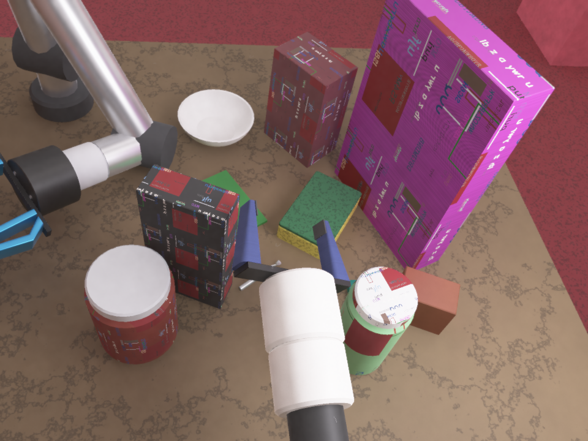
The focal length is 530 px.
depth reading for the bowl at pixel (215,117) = 82.9 cm
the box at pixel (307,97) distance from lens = 70.9 cm
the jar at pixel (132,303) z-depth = 50.3 cm
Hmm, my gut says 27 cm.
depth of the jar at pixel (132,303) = 50.3 cm
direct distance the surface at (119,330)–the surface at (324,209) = 31.4 cm
